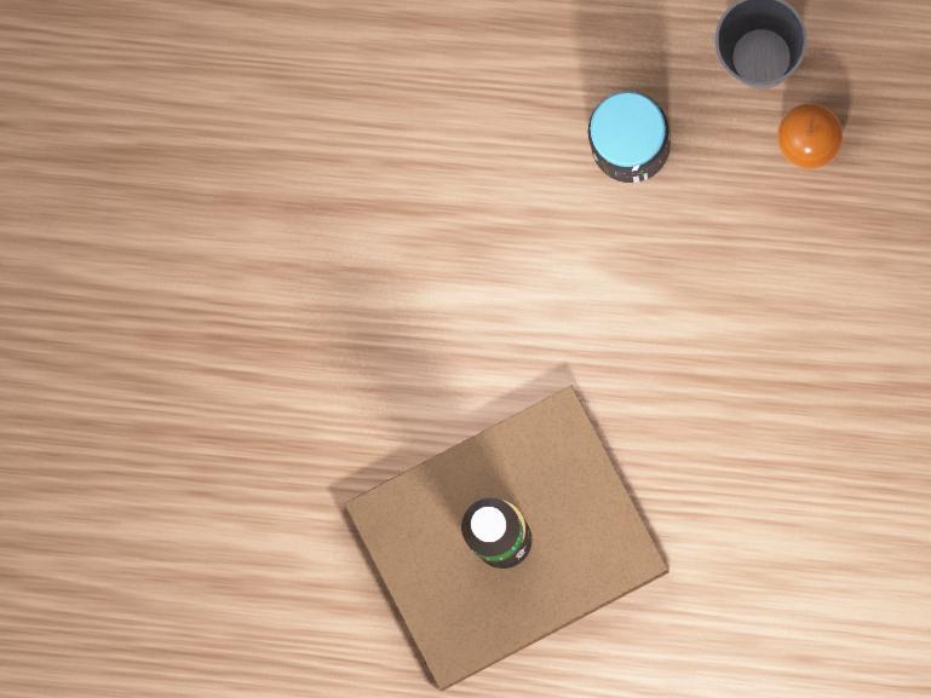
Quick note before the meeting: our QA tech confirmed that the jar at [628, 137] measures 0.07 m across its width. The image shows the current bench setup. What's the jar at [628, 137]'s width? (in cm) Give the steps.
Actual size = 7.0 cm (from the question)
There's nothing to calculate: the width is 7.0 cm.
